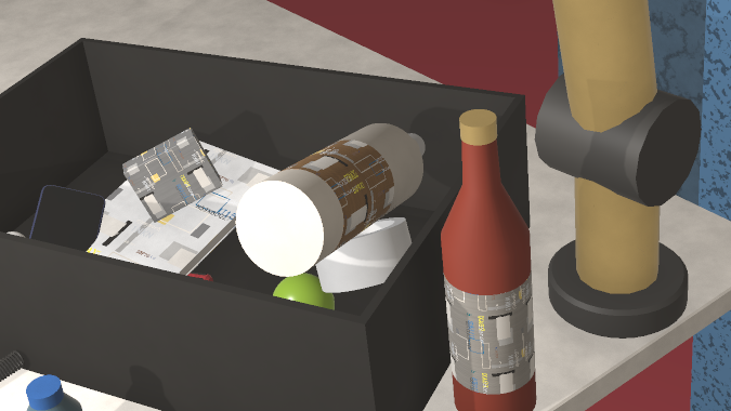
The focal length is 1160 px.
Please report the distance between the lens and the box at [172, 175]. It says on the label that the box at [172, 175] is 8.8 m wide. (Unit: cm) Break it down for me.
8.8 m can't be right, so I'll go by the picture.
Real size ≈ 8.8 cm
Edges: (137, 194), (206, 156)
Apparent size = √((206 - 137)² + (194 - 156)²) = 79 px
Distance = focal length · real size / apparent size = 1160 · 8.8 / 79 = 129.2 cm
